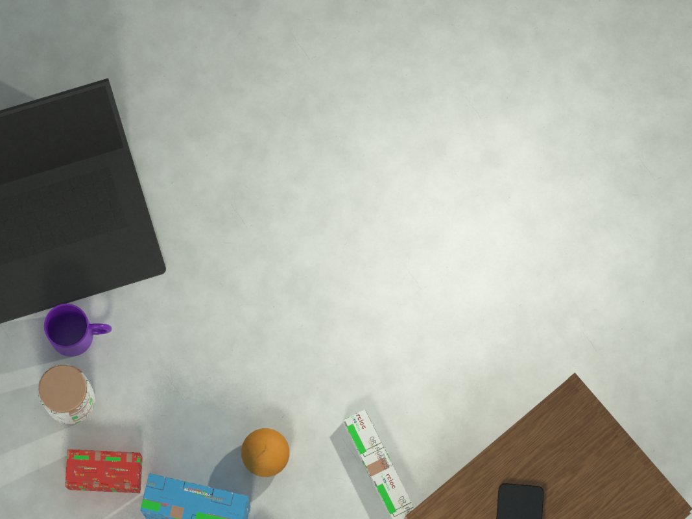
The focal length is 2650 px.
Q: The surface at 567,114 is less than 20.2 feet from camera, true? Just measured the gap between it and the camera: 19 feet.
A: Yes.
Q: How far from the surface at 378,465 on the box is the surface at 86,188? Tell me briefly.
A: 2.9 feet
